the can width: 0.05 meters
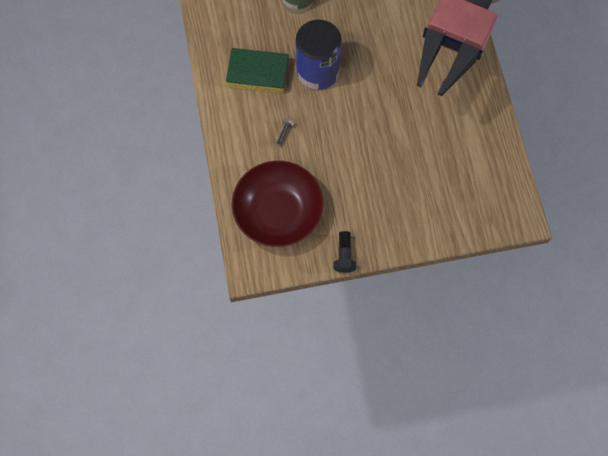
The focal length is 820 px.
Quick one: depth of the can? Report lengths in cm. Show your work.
Physical size ≈ 5.0 cm, as given
Edges: (296, 54), (340, 54)
Apparent size = 340 - 296 = 44 px
Distance = focal length × physical size / apparent size = 820 × 5.0 / 44 = 93.2 cm
